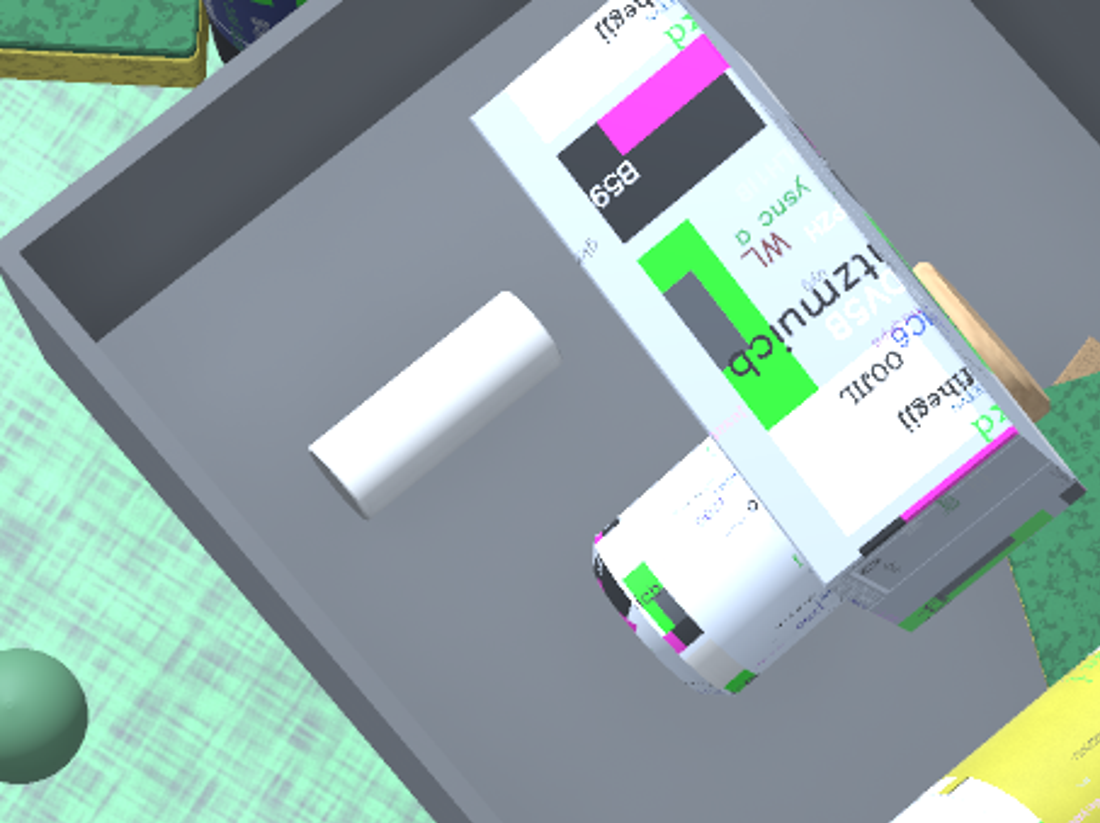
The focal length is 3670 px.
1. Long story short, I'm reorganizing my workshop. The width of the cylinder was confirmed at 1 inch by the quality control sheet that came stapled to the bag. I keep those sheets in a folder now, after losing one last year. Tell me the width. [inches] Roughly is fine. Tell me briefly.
For the cylinder, the width is 1 inch.
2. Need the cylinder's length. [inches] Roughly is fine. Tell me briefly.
The true length of the cylinder, not its pixel size, is 3 inches.
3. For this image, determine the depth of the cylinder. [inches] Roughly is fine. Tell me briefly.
The cylinder is at a depth of 41 inches.
